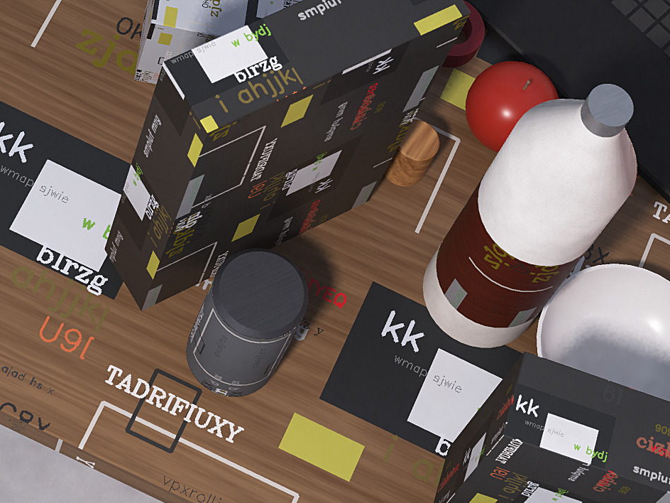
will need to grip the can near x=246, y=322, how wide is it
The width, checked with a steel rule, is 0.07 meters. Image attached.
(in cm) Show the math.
Real size = 7.0 cm (from the question)
There's nothing to calculate: the width is 7.0 cm.
